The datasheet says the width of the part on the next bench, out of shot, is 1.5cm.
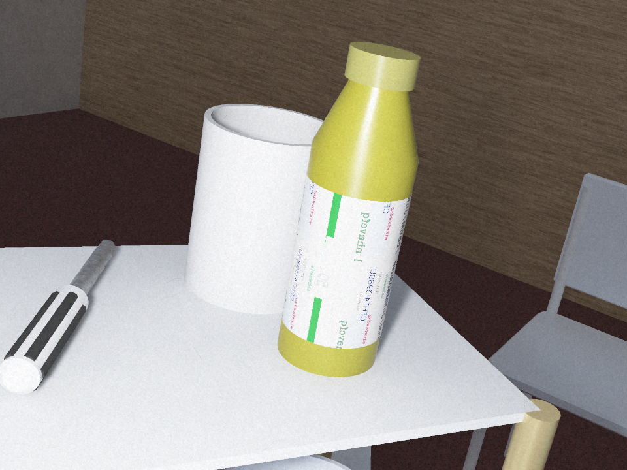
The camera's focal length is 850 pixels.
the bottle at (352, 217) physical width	5cm.
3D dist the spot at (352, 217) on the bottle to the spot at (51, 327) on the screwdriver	13cm.
